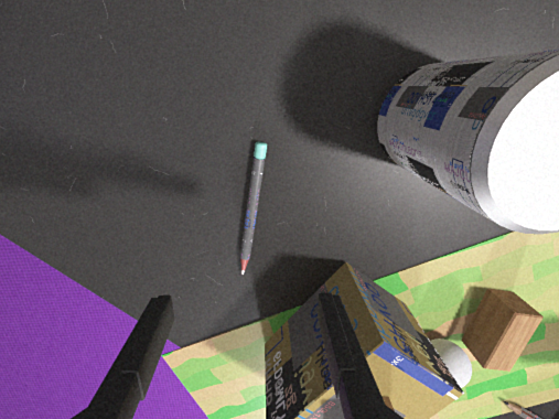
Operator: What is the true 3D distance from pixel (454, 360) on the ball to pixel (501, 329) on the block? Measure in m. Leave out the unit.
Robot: 0.045
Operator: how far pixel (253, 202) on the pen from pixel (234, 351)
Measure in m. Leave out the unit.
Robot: 0.161
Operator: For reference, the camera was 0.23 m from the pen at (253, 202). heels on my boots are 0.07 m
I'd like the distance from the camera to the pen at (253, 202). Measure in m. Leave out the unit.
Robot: 0.23
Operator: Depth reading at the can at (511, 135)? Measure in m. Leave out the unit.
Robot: 0.116
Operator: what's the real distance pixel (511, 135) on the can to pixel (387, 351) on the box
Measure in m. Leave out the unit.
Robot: 0.136
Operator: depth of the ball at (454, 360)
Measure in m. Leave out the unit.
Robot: 0.274
